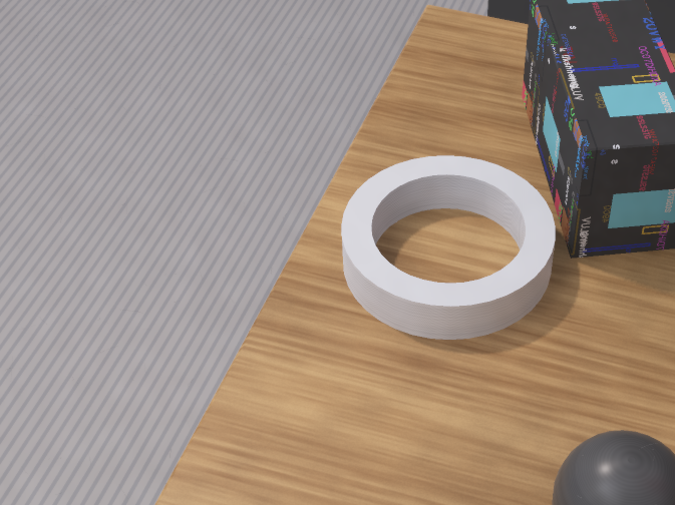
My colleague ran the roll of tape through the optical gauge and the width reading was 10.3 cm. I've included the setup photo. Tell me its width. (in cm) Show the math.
Real size = 10.3 cm (as stated)
Answer: 10.3 cm
